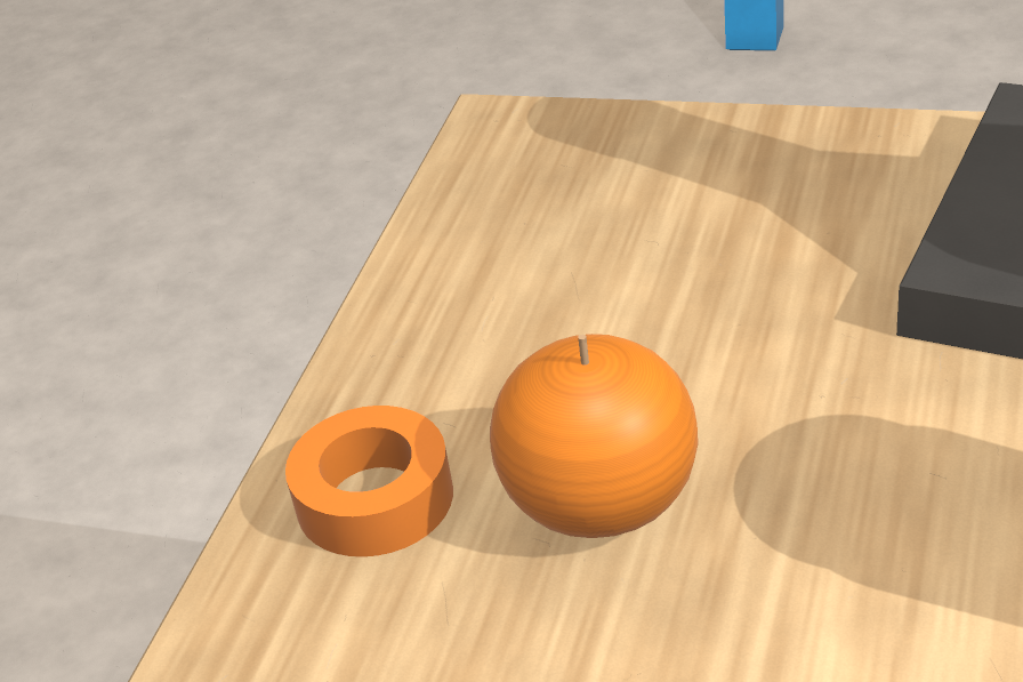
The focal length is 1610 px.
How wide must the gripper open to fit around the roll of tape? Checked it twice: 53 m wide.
I think there's been a mix-up: it looks like 53 millimeters, not 53 m.
